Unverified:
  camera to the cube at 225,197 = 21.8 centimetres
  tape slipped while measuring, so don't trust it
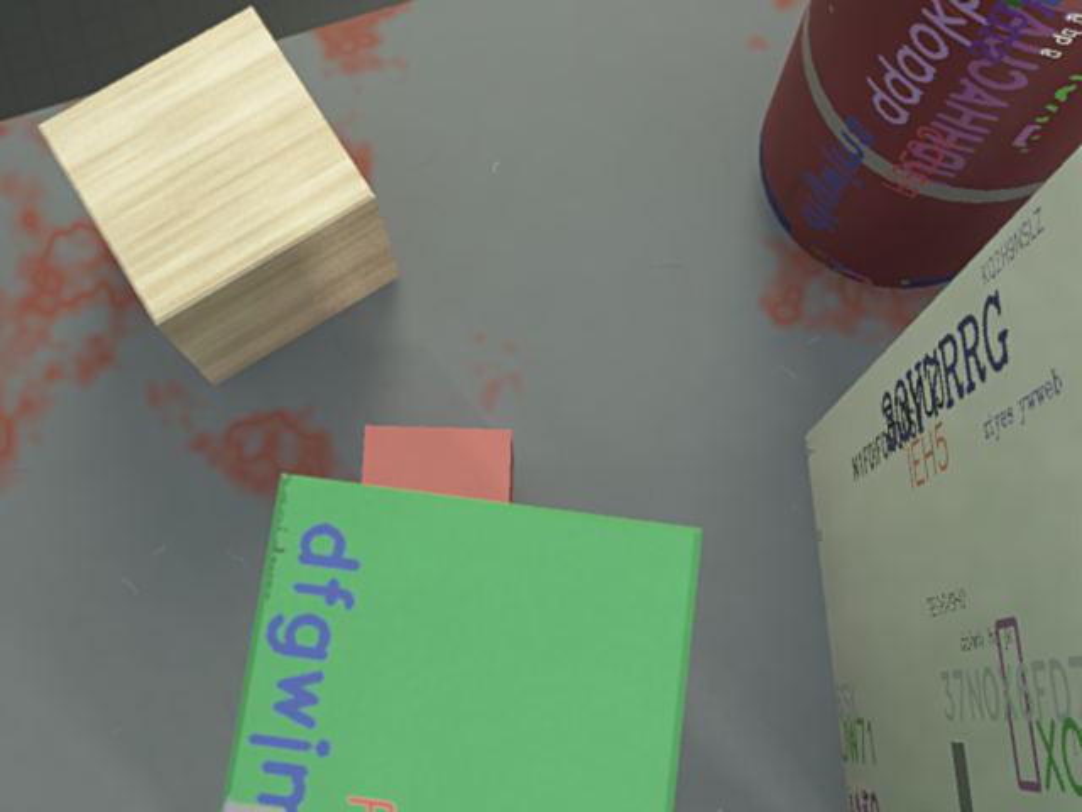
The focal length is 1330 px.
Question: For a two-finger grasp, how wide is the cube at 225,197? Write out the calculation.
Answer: Distance from the camera ≈ 27.1 cm
Edge pixels: (119, 260), (332, 133)
Size in pixels = √((332 - 119)² + (260 - 133)²) = 248 px
Actual size = distance from the camera · size in pixels / focal length = 27.1 · 248 / 1330 = 5.1 cm
